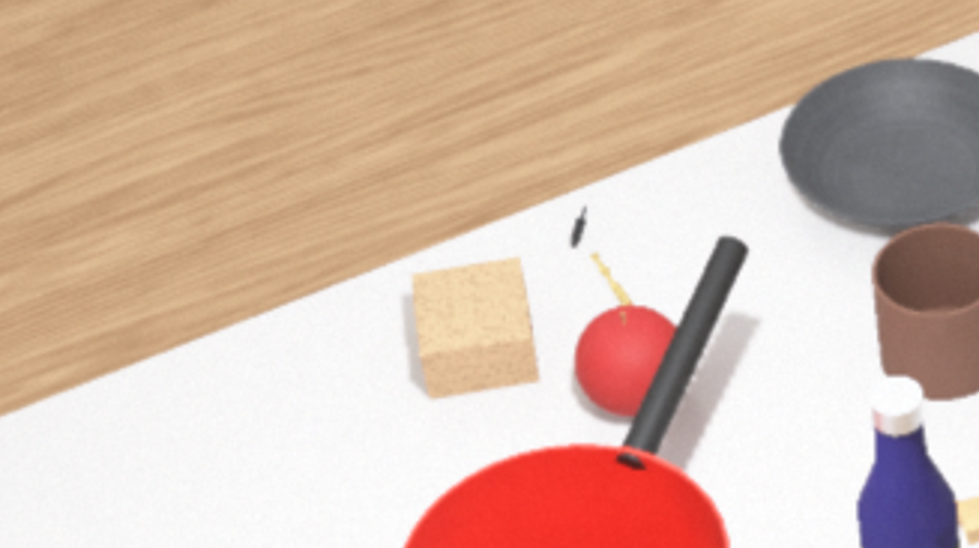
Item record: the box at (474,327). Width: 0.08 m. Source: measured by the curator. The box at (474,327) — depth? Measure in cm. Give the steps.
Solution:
True span ≈ 8.0 cm (as stated)
Edges: (420, 336), (529, 318)
Apparent span = sqrt((529 - 420)^2 + (336 - 318)^2) = 110 px
Focal length ≈ 3780 px
Depth = focal length * true span / apparent span = 3780 * 8.0 / 110 = 274.9 cm
